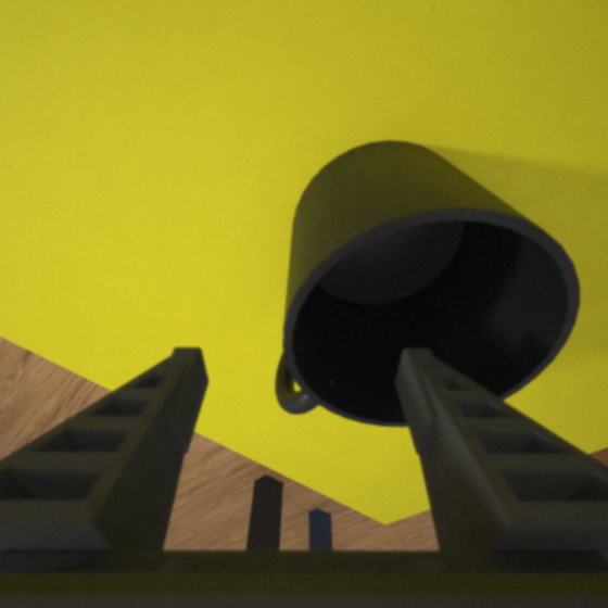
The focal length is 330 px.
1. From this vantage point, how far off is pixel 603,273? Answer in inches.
7.1 inches
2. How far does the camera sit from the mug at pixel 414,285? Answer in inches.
7.1 inches
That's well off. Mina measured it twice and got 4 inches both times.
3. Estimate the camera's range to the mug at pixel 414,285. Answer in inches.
4 inches
